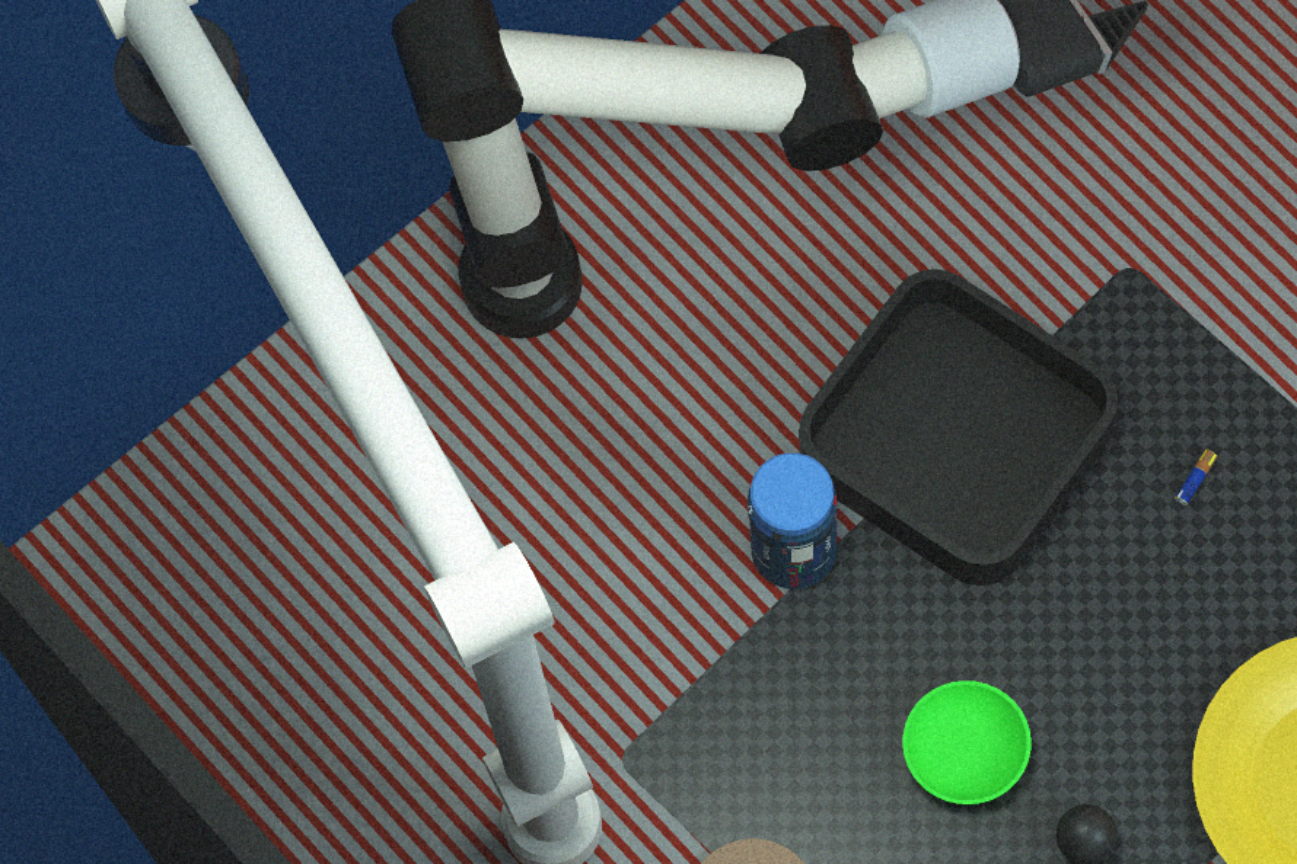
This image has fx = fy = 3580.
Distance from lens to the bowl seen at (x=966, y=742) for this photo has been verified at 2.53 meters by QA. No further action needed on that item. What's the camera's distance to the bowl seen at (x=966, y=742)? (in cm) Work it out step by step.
Depth: about 253.0 cm (as stated)
No estimate is needed, so the answer is 253.0 cm.
